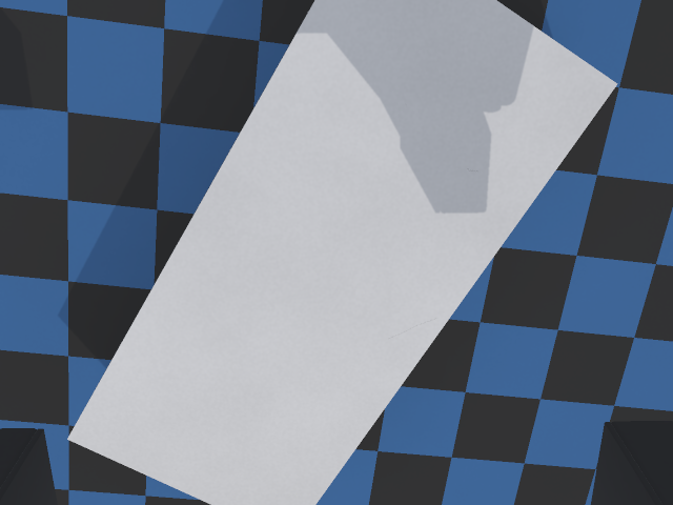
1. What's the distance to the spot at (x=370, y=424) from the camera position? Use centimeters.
About 15.1cm
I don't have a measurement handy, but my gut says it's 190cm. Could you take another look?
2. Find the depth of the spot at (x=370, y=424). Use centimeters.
About 15.1cm
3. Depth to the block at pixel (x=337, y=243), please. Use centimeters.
About 13.7cm
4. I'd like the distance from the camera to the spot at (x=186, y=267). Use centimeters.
About 13.8cm
